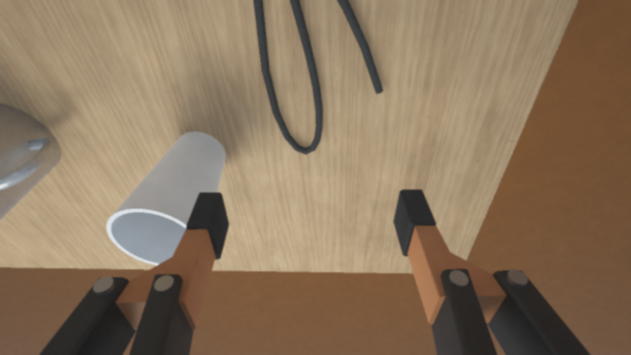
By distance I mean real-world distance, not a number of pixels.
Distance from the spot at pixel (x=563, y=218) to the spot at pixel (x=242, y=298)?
180 centimeters
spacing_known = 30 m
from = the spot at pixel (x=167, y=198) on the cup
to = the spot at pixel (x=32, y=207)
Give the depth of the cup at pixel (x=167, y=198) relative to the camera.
24.1 centimeters
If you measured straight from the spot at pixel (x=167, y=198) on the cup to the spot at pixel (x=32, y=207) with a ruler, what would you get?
I think there's been a mix-up: it looks like 30 centimeters, not 30 m.
